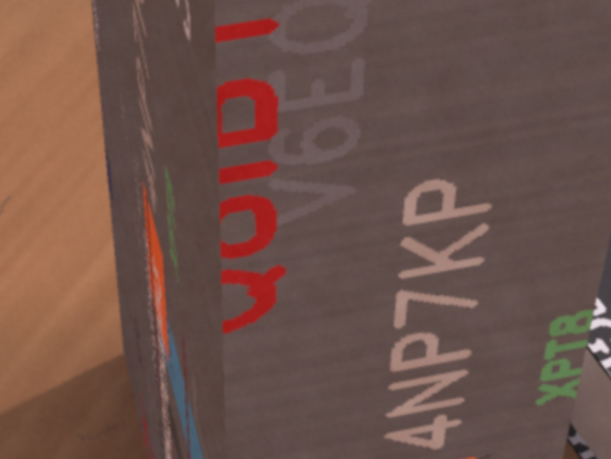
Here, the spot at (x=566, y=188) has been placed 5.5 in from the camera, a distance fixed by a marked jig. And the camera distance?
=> 5.5 in
